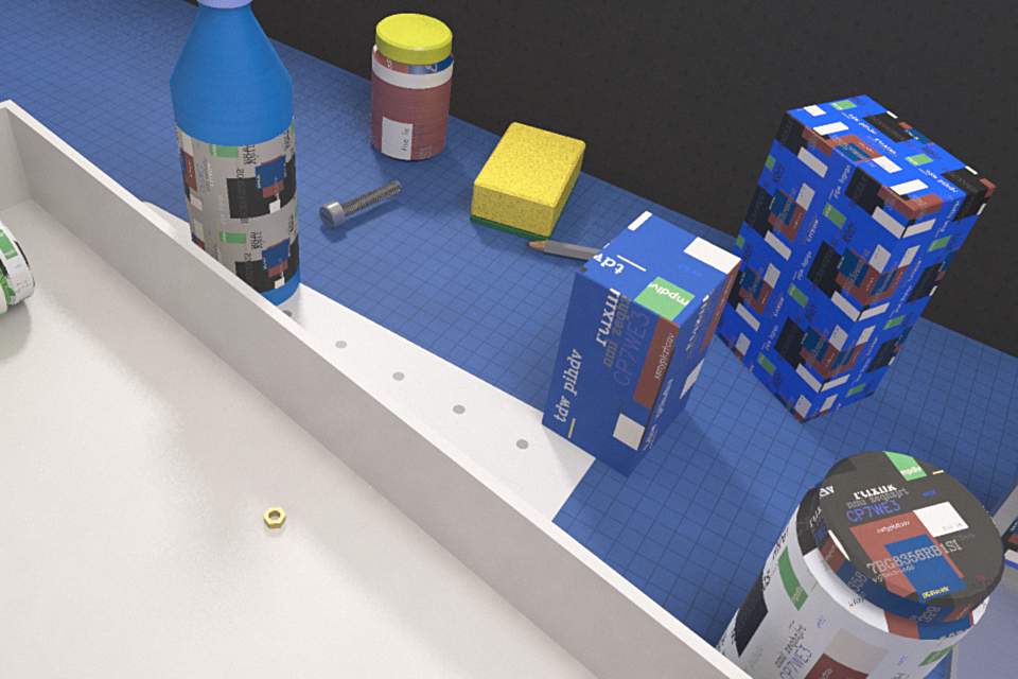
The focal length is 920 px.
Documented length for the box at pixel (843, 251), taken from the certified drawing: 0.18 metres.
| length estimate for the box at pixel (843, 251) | 0.18 metres. |
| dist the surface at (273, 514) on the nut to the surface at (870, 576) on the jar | 0.3 metres. |
